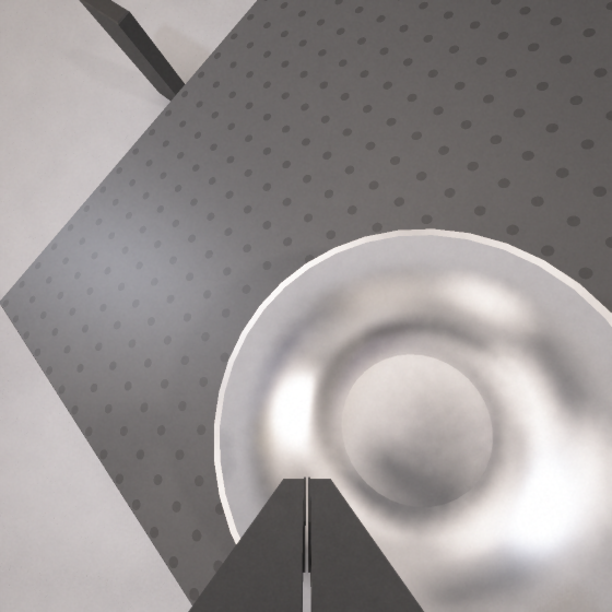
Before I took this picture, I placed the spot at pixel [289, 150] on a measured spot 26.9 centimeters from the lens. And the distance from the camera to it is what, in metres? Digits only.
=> 0.269
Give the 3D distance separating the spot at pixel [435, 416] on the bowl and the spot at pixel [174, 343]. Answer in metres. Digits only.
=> 0.168
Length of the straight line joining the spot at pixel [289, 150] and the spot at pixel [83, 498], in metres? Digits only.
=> 1.27
